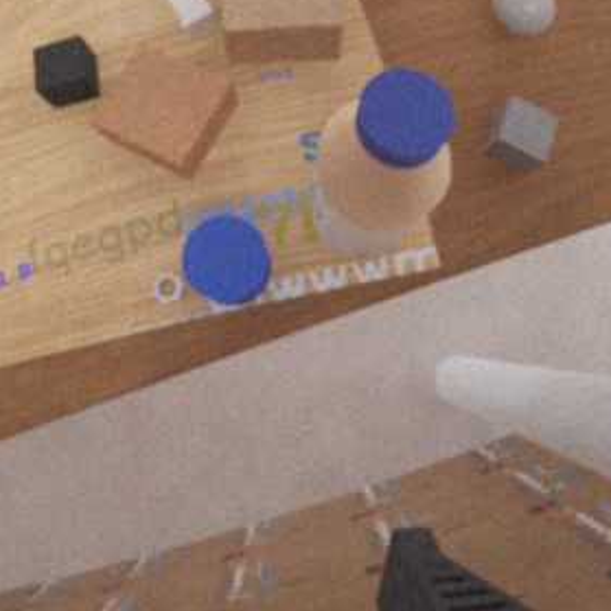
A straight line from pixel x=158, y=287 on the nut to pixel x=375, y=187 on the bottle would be 16.8 centimetres long.
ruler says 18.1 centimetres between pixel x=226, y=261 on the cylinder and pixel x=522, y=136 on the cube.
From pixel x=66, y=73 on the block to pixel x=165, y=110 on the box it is 6.9 centimetres.
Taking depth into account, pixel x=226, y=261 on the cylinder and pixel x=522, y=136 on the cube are 18.1 centimetres apart.
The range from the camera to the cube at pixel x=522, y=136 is 31.4 centimetres.
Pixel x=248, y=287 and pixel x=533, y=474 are 71.7 centimetres apart.
